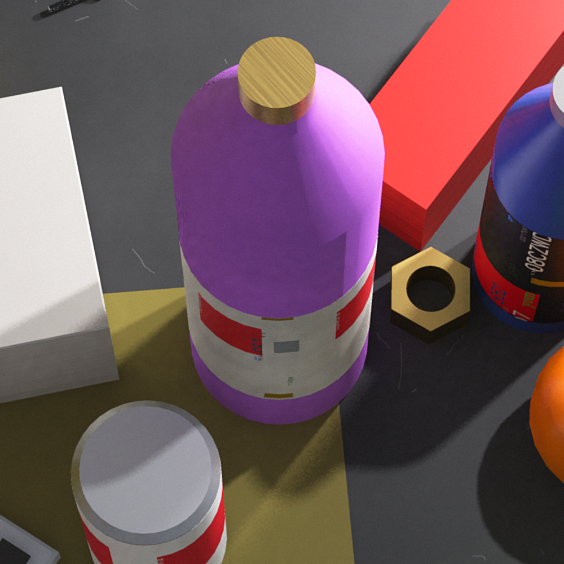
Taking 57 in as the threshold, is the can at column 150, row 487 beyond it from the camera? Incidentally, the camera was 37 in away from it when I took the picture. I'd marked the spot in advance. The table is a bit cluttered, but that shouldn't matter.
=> No.
